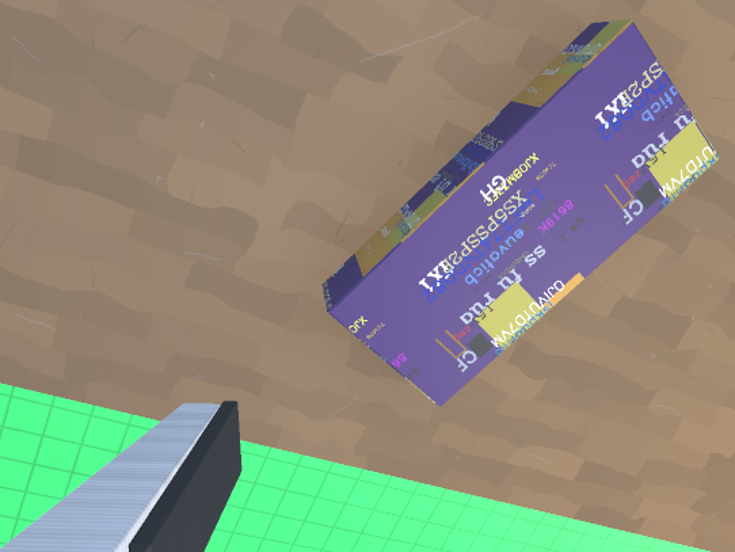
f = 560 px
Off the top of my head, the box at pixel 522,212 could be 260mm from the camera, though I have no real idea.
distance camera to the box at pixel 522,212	217mm.
